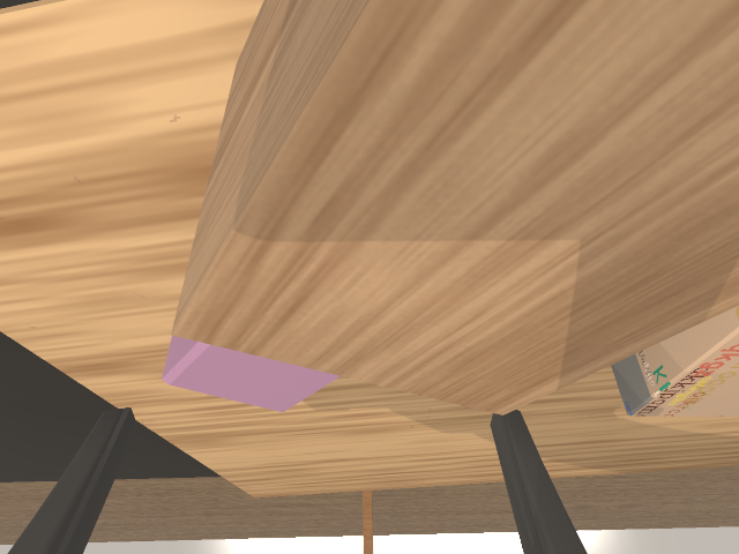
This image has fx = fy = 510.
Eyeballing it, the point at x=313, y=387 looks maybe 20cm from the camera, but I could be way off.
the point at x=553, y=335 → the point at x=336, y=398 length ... 16cm
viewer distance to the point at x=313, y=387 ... 11cm
